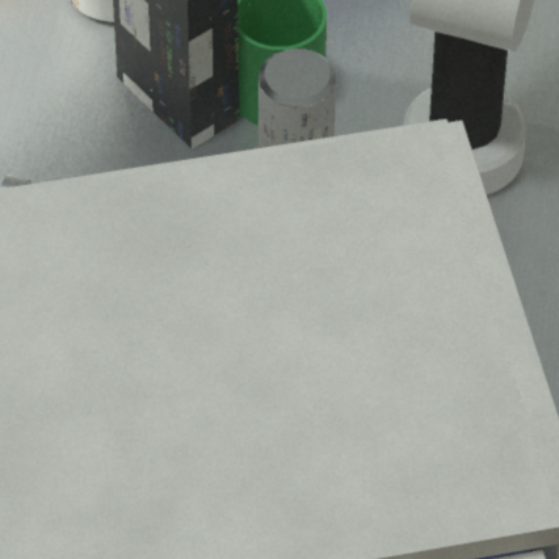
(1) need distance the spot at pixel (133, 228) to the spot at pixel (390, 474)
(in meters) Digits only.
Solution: 0.23
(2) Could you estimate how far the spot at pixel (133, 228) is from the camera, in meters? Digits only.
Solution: 1.79
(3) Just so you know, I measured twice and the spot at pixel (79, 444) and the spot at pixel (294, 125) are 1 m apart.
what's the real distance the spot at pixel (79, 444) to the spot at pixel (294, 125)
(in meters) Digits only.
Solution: 1
